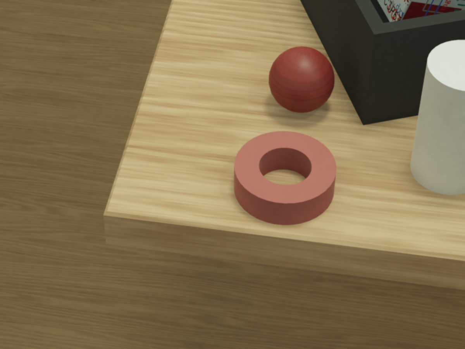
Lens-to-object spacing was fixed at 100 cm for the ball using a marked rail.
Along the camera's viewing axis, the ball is 100 cm out.
